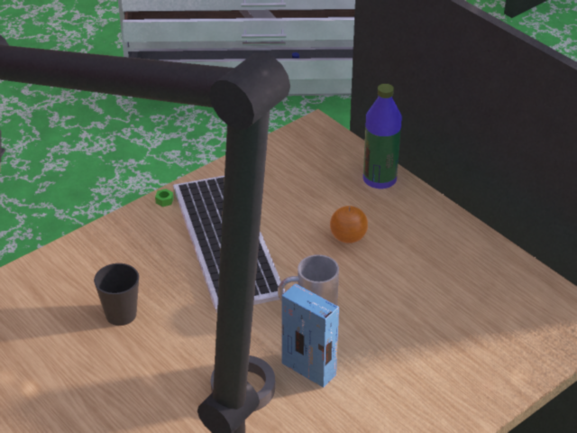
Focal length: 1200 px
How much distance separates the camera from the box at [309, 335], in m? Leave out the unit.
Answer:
1.94
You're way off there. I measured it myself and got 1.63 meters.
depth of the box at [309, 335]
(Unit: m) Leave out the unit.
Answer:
1.63
